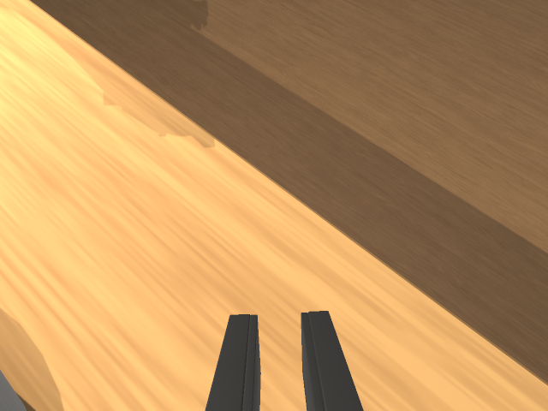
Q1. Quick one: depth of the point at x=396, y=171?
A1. 97.6 cm

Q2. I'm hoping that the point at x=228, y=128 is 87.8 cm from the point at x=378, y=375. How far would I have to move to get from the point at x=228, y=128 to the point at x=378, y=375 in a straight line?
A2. 90.6 cm

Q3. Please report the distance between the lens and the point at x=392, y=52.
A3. 115.7 cm

